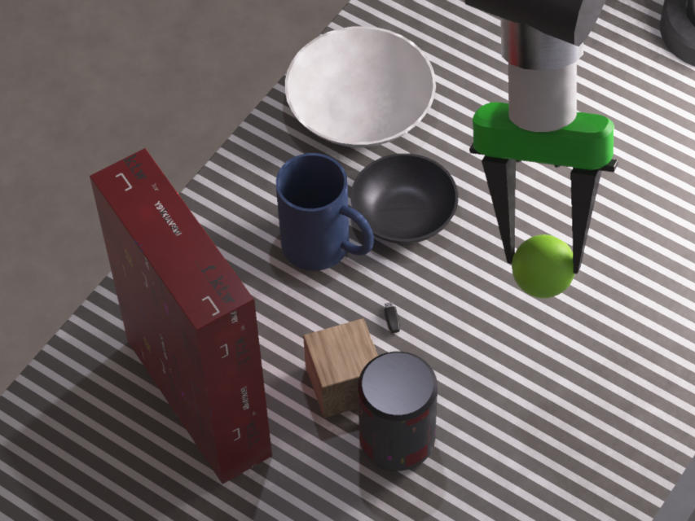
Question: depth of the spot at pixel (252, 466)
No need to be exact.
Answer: approximately 1.8m

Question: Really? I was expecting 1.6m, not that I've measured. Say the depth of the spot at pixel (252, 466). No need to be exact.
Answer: approximately 1.8m

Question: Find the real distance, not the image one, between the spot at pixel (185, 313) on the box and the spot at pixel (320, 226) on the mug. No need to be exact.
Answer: approximately 0.3m

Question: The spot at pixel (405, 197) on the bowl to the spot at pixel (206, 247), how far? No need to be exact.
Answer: approximately 0.4m

